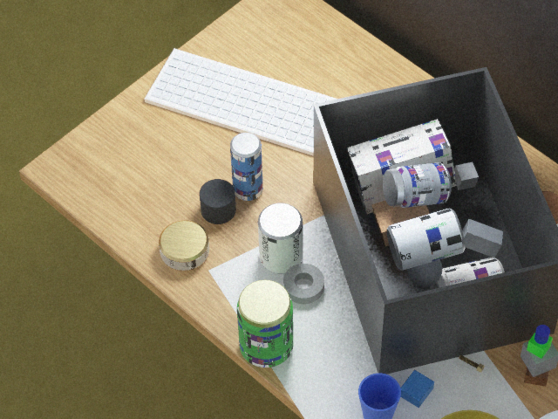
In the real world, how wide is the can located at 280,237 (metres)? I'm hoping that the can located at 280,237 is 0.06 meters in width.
0.07
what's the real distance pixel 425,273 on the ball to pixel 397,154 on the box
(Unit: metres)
0.22
